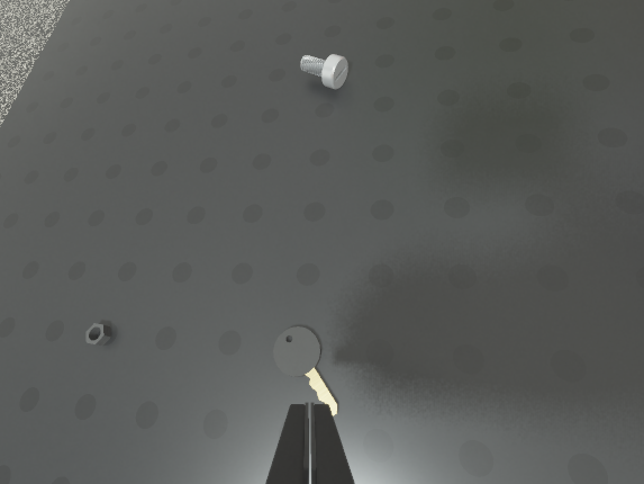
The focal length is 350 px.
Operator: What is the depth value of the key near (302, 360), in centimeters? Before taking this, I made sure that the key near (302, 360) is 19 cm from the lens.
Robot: 19 cm
